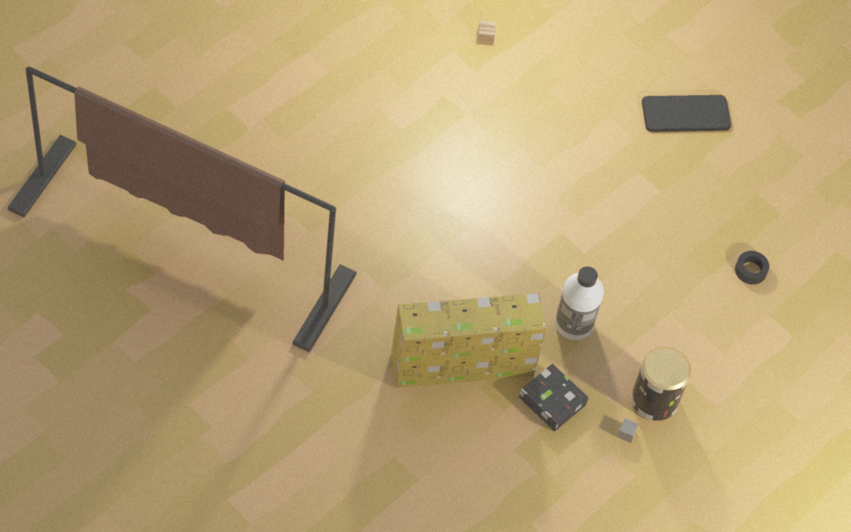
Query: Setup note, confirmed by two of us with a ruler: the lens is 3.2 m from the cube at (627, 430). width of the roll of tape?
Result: ~0.05 m.
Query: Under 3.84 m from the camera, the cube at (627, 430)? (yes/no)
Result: Yes.
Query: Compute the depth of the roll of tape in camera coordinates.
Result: ~3.37 m.
